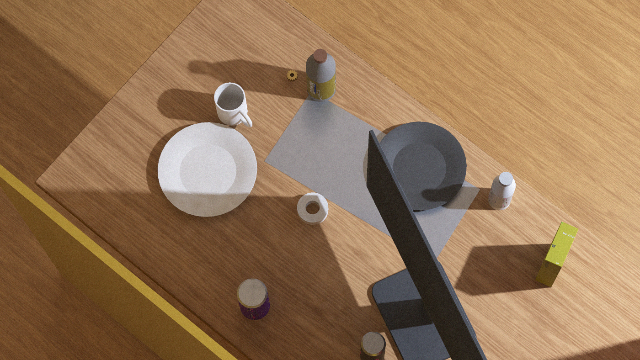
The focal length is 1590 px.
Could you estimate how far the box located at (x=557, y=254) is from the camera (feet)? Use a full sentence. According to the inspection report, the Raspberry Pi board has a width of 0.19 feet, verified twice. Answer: The scene depth at the box located at (x=557, y=254) is 11.1 feet.
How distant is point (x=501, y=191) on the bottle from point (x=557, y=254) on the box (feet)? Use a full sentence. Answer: The Euclidean distance from point (x=557, y=254) on the box to point (x=501, y=191) on the bottle measures 0.6 feet.
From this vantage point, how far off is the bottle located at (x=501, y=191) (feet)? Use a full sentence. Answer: The range from the camera to the bottle located at (x=501, y=191) is 11.4 feet.
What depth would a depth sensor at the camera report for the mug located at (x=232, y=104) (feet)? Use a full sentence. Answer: Relative to the camera, the mug located at (x=232, y=104) sits at a depth of 12 feet.
